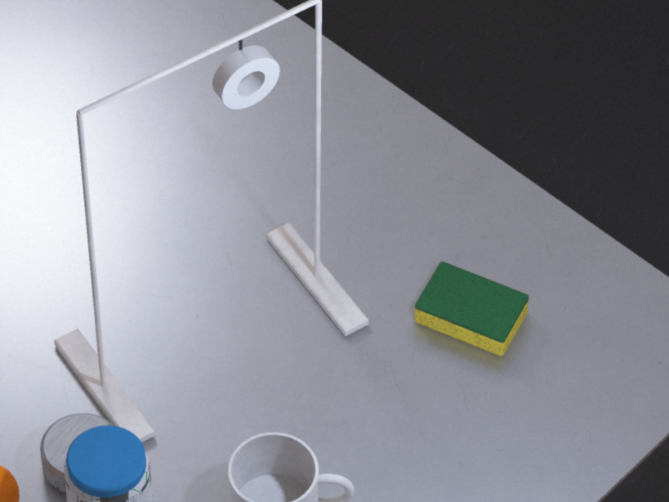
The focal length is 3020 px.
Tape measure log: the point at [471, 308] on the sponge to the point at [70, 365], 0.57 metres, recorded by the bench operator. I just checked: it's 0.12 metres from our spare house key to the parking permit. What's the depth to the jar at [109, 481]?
It's 3.92 metres away.

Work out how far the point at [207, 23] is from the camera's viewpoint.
Depth: 4.64 metres.

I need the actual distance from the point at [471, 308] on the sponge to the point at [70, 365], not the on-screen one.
The answer is 0.57 metres.

